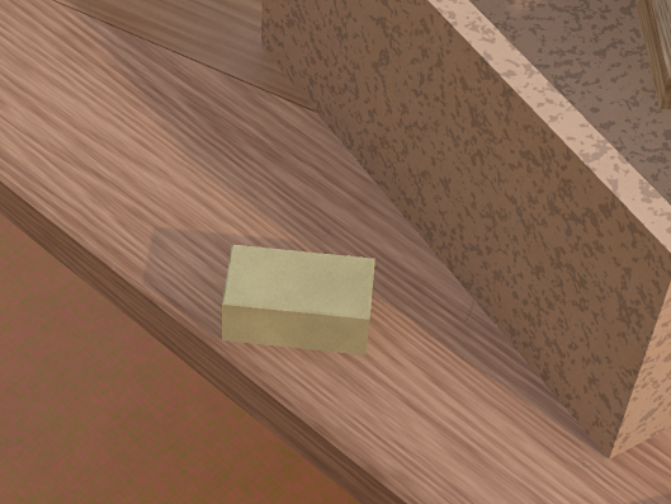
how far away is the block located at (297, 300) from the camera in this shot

24.8 in

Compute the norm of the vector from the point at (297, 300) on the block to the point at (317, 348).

1 in

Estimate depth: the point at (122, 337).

54.5 in

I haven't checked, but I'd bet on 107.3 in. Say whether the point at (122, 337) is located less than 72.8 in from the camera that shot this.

Yep

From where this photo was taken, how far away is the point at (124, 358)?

53.9 in

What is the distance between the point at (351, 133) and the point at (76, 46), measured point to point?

5.6 in

